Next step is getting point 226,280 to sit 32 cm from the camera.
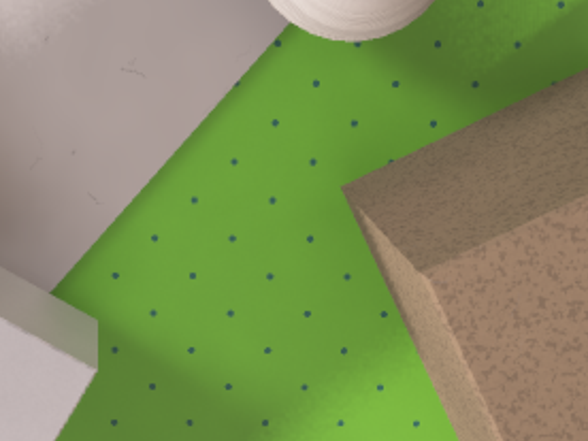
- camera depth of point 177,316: 30.5 cm
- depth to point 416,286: 24.5 cm
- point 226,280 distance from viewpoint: 30.4 cm
